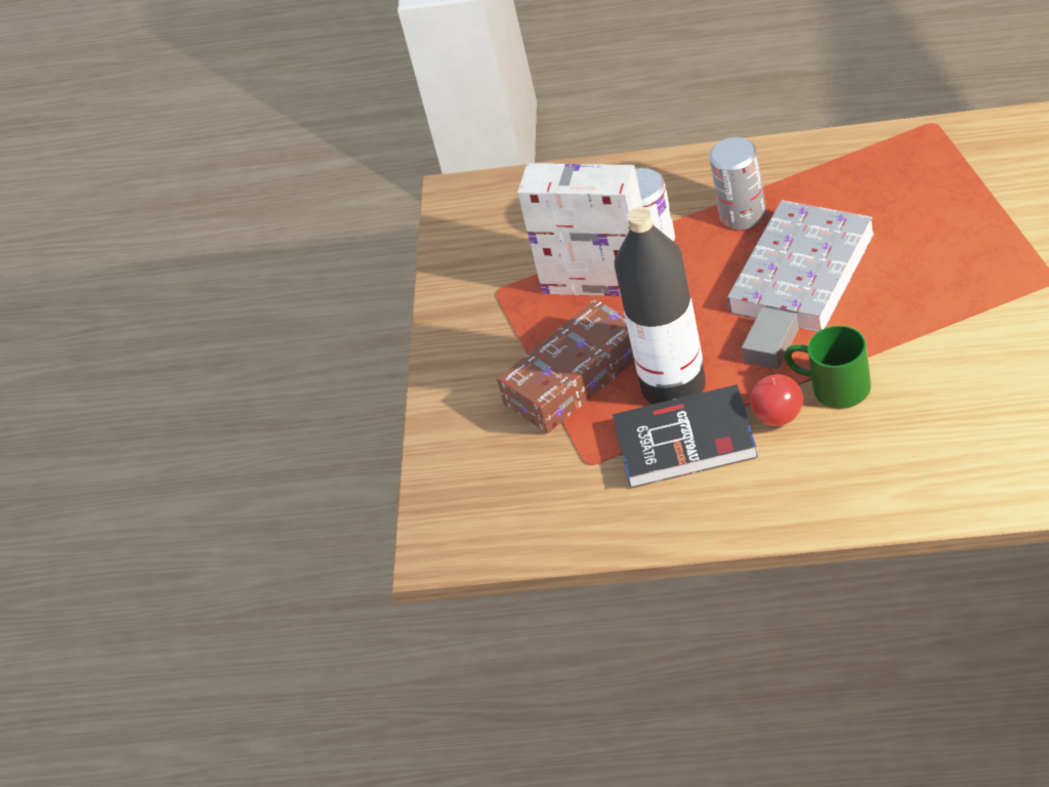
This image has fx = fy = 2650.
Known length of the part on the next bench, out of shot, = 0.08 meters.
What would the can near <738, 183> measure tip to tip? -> 0.13 meters.
